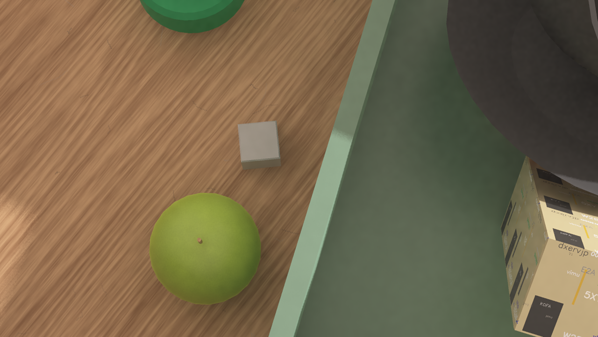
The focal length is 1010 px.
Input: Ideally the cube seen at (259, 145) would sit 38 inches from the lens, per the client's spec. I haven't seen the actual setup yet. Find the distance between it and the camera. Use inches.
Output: 27.2 inches
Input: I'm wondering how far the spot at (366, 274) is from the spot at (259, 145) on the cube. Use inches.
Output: 4.5 inches
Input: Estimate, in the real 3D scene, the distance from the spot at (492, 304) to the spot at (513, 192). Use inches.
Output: 3.1 inches
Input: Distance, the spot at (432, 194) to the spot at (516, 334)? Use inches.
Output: 4.4 inches
